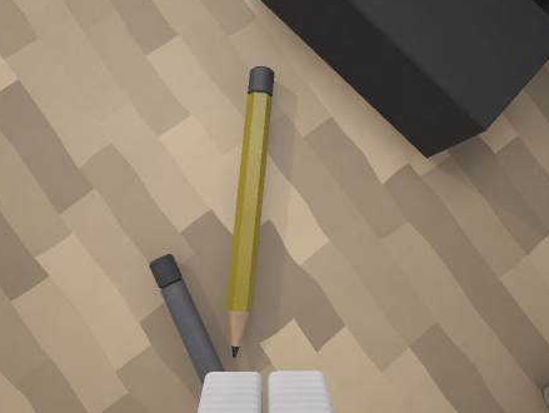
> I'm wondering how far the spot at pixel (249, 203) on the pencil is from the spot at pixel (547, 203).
0.128 m
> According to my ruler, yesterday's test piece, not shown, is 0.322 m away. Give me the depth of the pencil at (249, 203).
0.171 m
